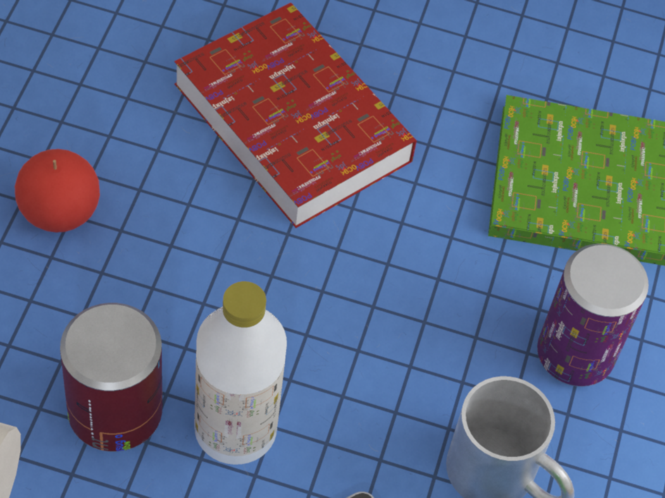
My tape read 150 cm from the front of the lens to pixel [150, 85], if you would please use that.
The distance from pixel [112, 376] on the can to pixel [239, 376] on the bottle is 10 cm.
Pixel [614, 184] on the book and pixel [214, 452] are 43 cm apart.
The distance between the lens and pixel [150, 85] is 150 cm.
